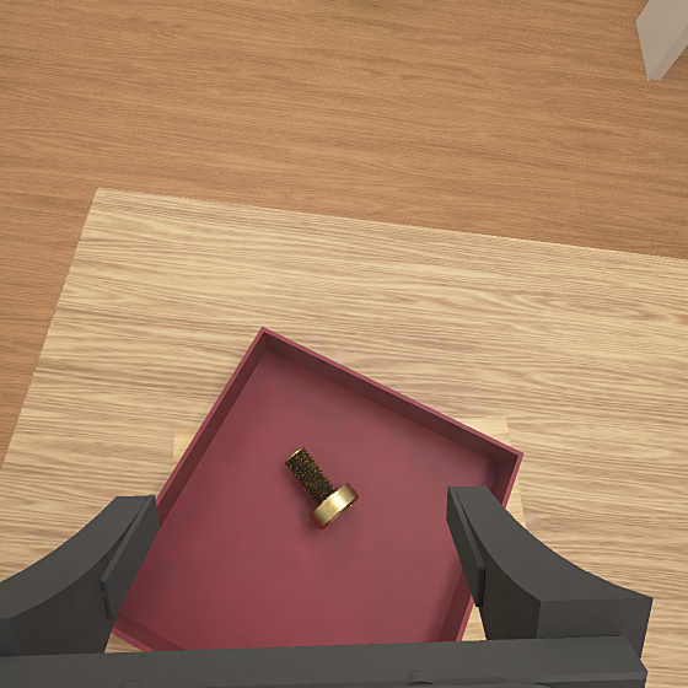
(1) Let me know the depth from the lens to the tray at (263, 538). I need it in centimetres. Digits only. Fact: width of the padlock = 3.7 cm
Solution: 37.7
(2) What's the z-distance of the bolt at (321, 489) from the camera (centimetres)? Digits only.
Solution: 36.9
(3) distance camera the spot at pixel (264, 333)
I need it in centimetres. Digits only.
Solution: 40.2
